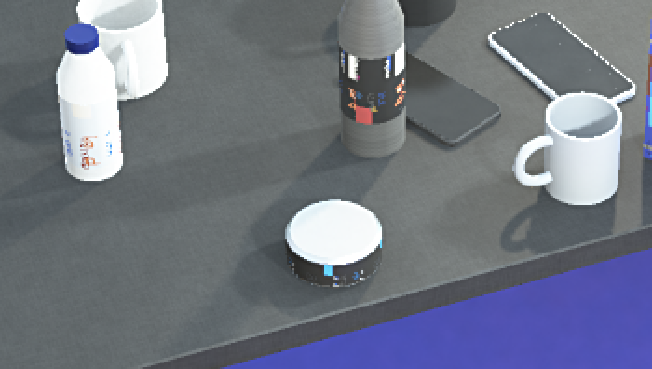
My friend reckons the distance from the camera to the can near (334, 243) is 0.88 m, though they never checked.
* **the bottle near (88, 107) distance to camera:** 2.58 m
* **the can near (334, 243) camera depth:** 2.51 m
